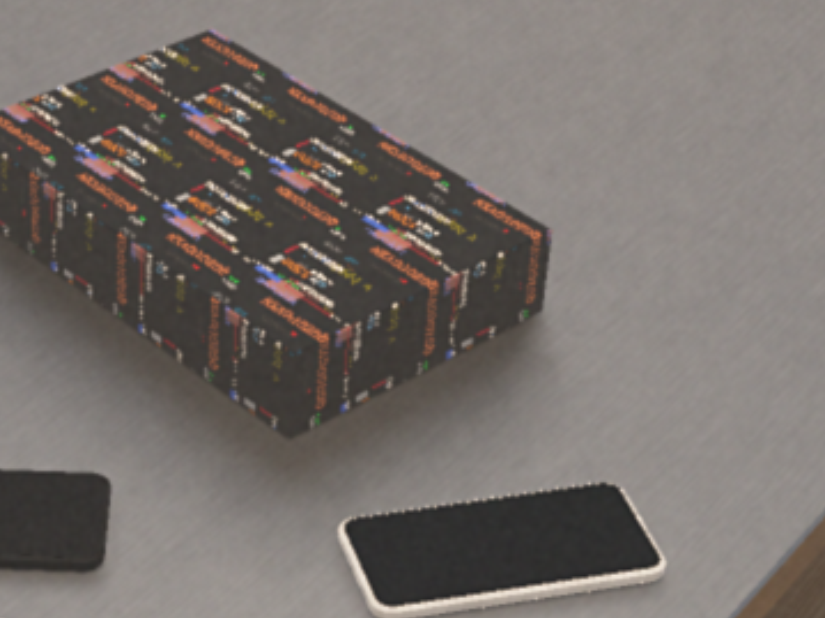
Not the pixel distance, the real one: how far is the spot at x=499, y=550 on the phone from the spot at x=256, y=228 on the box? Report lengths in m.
0.25 m
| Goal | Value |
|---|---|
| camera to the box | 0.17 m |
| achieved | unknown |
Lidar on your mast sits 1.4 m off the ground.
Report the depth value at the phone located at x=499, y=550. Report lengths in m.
Depth: 1.24 m.
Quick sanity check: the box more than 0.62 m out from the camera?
Yes
